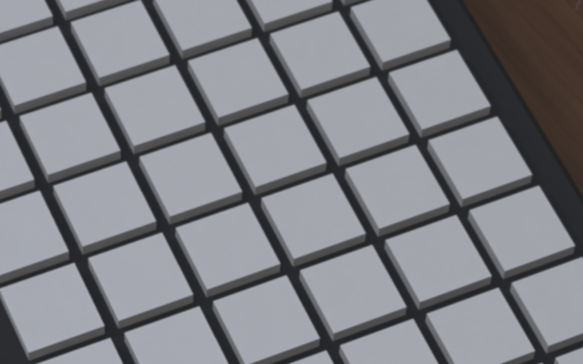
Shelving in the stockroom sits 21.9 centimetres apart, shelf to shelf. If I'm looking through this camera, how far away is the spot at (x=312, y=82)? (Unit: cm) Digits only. 56.1
